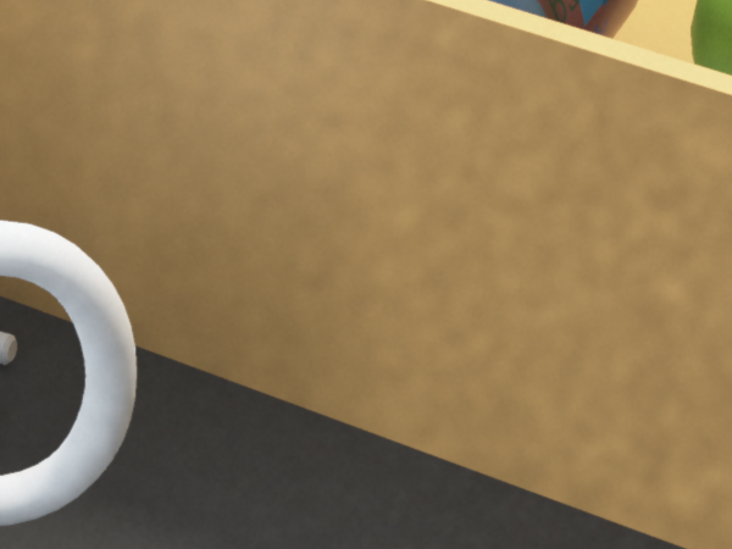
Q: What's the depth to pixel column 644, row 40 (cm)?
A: 69.3 cm
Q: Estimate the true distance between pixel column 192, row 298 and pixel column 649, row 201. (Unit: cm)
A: 12.4 cm
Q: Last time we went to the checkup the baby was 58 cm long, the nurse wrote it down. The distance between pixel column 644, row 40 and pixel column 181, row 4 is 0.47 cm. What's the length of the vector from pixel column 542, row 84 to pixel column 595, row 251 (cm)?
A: 3.9 cm
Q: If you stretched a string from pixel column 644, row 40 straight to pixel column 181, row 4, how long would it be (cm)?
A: 0.47 cm can't be right. It looks like about 19 cm.
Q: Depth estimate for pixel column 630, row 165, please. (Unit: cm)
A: 50.7 cm
